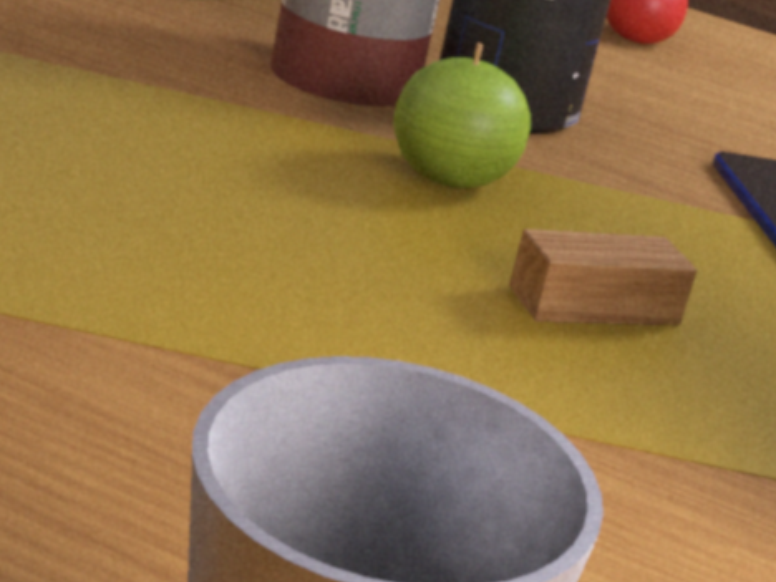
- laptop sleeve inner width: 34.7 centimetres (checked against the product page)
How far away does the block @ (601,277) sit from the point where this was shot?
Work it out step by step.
Actual span ≈ 7.8 cm
Edge pixels: (511, 273), (692, 283)
Span in the image = √((692 - 511)² + (283 - 273)²) = 181 px
Focal length ≈ 1440 px
Depth = focal length · actual span / span in the image = 1440 · 7.8 / 181 = 62.1 cm
